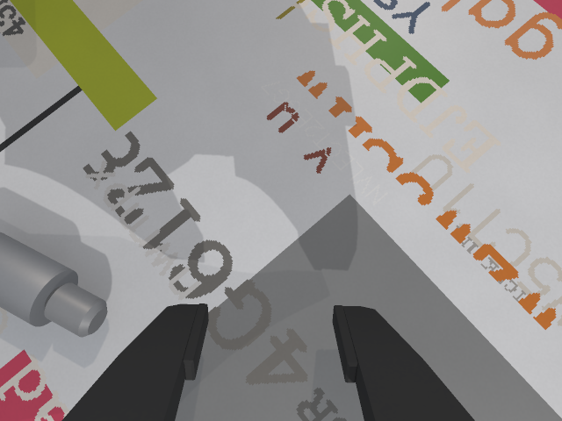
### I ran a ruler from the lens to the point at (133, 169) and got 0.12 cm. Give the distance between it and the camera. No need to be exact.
It looks closer to 0.12 meters, so I'd double-check that 0.12 cm.

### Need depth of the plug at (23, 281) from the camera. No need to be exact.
0.1 meters.

